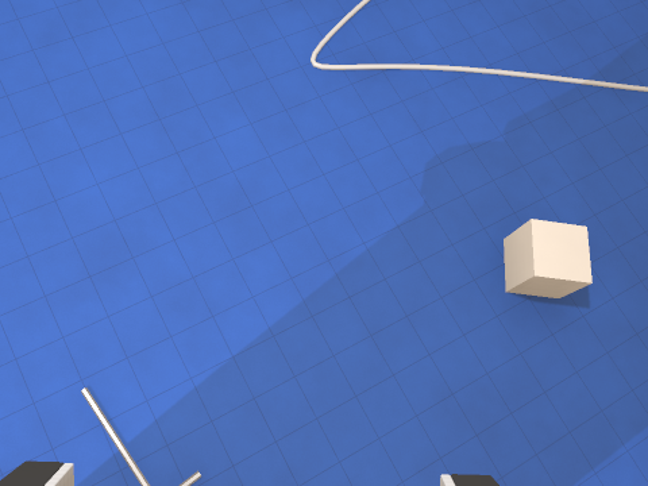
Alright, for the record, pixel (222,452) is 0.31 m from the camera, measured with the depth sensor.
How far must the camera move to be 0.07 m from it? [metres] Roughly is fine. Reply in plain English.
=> Going by the figure you gave, it's 0.24 m.
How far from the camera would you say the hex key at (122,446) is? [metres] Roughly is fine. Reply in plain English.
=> The depth of the hex key at (122,446) is 0.3 m.
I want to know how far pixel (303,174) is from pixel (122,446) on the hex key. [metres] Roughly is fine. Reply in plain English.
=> The segment joining pixel (122,446) on the hex key and pixel (303,174) has a length of 0.18 m.
